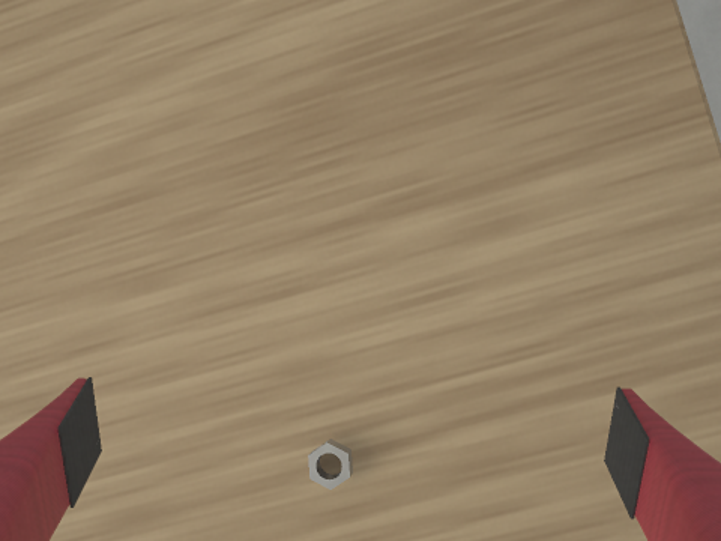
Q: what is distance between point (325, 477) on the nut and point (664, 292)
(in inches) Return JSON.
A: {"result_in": 4.7}
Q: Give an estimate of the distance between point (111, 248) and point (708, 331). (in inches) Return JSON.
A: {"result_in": 7.6}
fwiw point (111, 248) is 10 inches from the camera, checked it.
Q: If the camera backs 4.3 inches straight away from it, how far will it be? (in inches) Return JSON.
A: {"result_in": 14.3}
